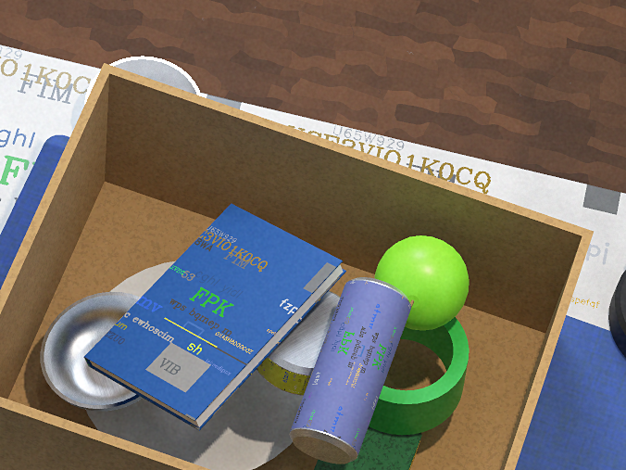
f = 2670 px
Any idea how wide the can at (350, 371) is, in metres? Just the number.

0.05

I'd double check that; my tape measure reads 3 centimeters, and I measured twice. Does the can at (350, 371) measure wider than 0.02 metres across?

yes

